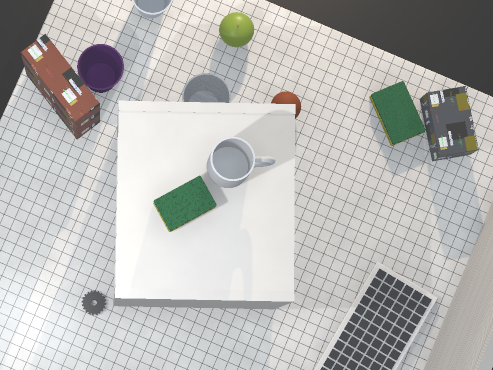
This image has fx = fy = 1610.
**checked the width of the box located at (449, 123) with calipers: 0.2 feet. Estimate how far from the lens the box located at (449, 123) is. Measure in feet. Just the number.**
6.9

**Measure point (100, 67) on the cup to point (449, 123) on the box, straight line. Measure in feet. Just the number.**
1.5

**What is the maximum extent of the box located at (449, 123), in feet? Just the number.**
0.3

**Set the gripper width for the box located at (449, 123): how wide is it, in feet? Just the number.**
0.2

